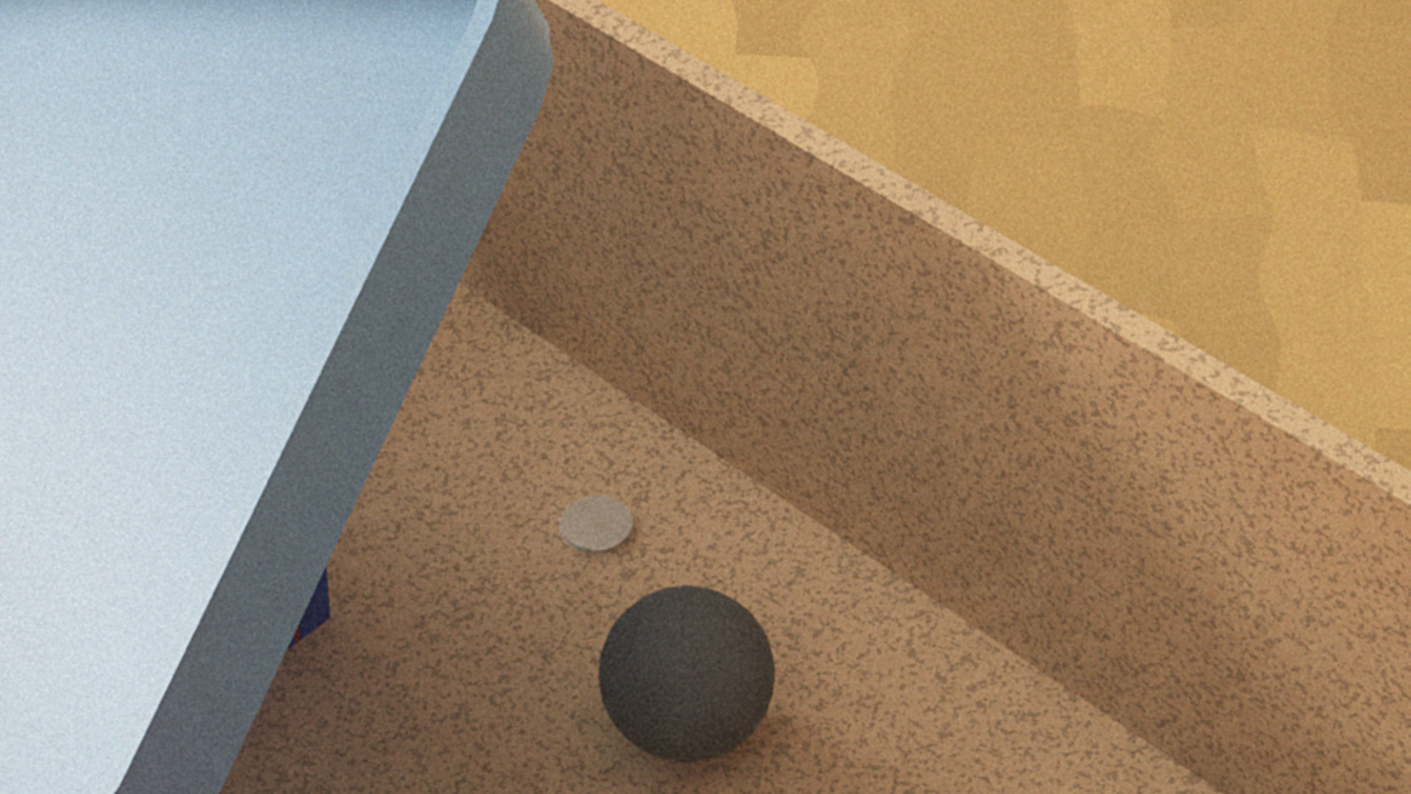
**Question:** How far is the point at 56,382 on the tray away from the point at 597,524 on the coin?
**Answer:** About 17.2 cm apart.

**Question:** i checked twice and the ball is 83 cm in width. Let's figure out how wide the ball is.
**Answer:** It looks closer to 3.9 cm, so I'd double-check that 83 cm.

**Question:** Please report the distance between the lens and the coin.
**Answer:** I'd say 78.7 cm.

